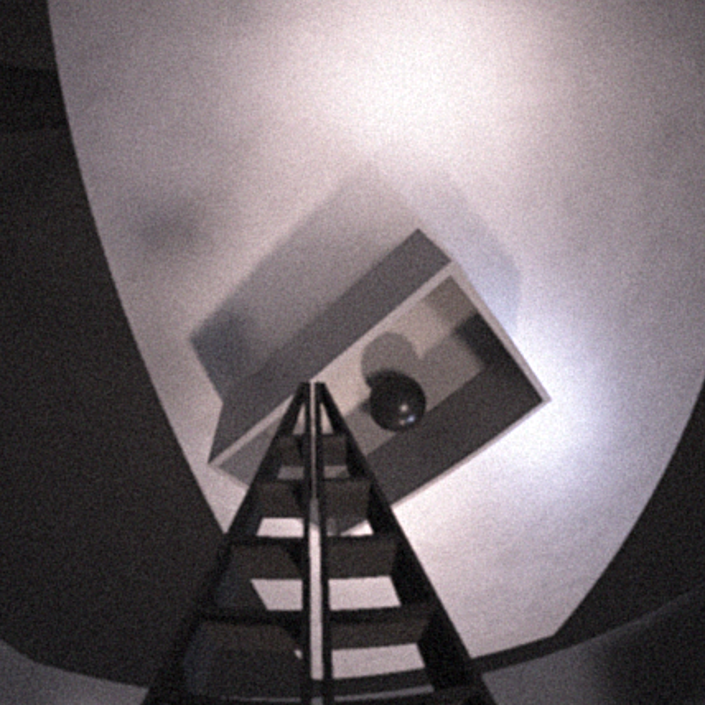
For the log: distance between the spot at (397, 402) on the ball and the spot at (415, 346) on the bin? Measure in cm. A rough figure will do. 5
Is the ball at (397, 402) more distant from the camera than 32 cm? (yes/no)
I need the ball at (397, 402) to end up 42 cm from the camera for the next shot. no
